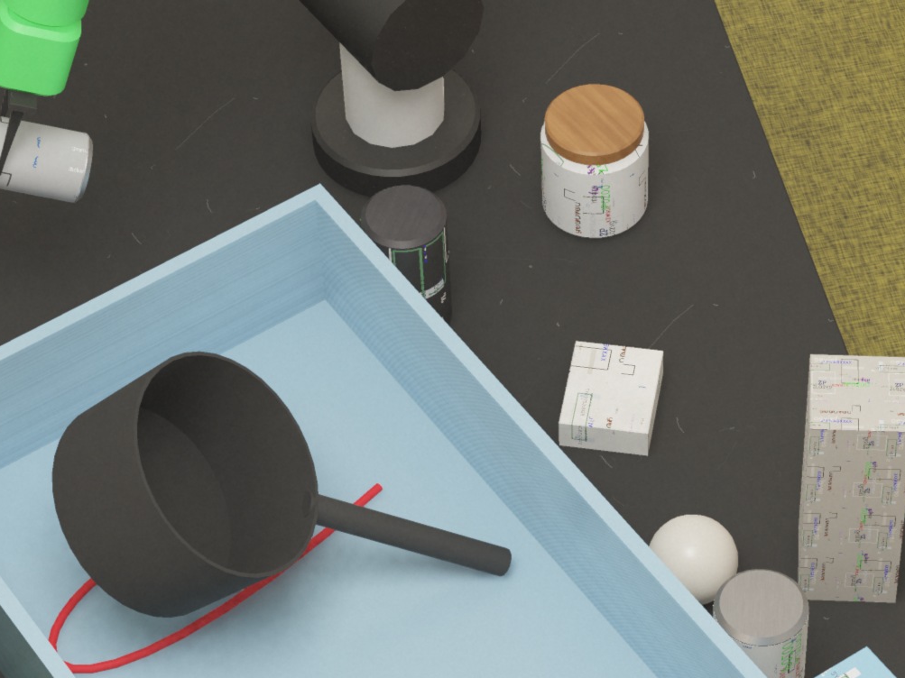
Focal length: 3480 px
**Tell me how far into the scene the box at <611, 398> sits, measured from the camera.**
Approximately 8.7 ft.

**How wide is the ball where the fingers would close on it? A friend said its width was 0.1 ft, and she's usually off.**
Close to 0.2 ft.

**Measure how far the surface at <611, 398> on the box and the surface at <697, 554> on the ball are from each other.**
The distance is about 0.6 ft.

